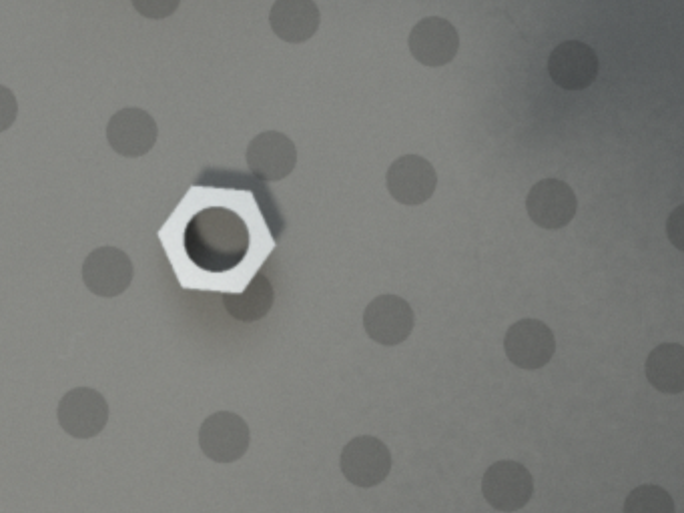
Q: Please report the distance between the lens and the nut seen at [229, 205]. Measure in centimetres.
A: 24 cm
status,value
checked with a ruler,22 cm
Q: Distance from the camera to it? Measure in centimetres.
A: 22 cm
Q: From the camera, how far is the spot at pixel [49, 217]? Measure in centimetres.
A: 22.5 cm
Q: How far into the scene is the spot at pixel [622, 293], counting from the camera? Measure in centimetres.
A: 23.4 cm
